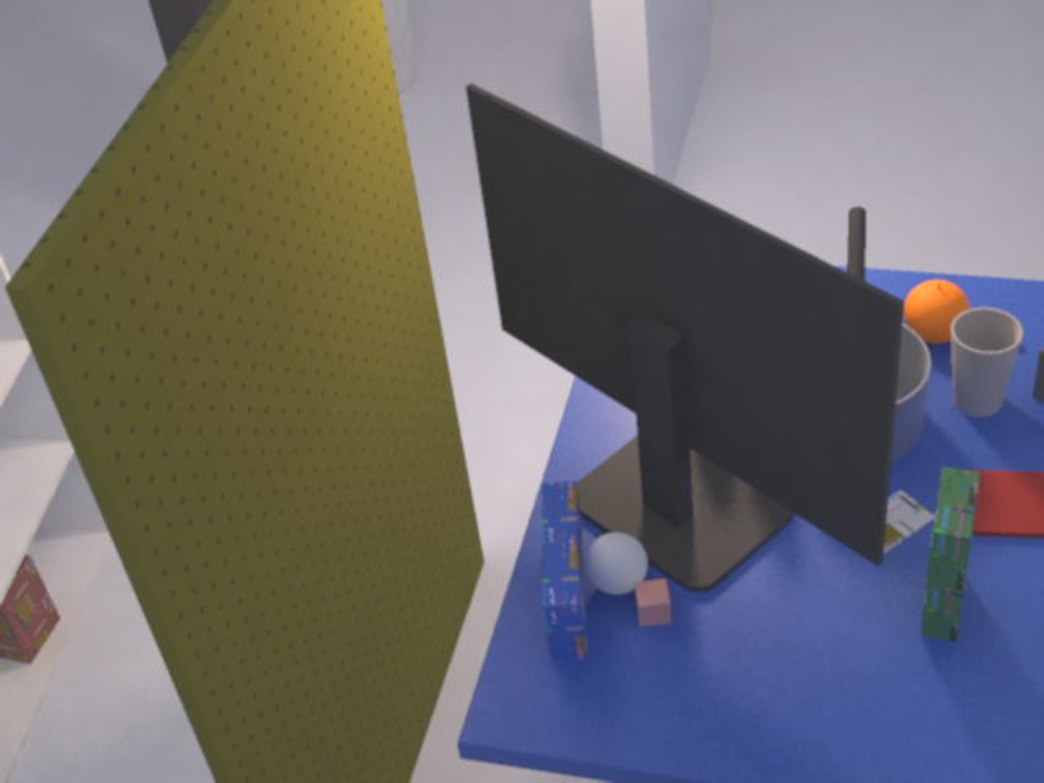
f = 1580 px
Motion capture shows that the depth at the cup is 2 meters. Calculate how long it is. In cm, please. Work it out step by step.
Depth = 200.0 cm (from the question)
Opposite edges: (986, 309), (986, 415)
Apparent span = 415 − 309 = 106 px
Physical span = depth × apparent span ÷ focal length = 200.0 × 106 ÷ 1580 = 13.4 cm
